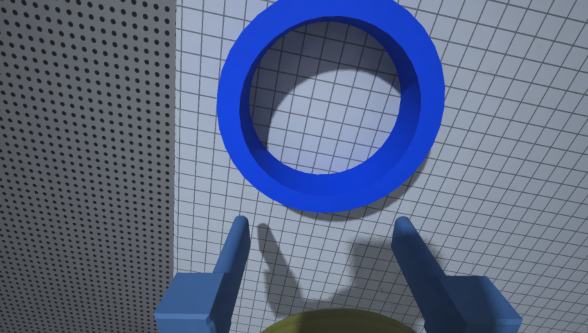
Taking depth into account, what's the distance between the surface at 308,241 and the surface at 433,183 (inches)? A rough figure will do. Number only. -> 3
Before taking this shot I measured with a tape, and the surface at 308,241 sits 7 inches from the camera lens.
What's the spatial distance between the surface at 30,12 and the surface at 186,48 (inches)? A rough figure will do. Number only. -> 47
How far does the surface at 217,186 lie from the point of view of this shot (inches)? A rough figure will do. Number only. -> 6
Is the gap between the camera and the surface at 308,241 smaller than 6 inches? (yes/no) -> No.
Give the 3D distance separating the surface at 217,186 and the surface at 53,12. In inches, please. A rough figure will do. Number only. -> 45
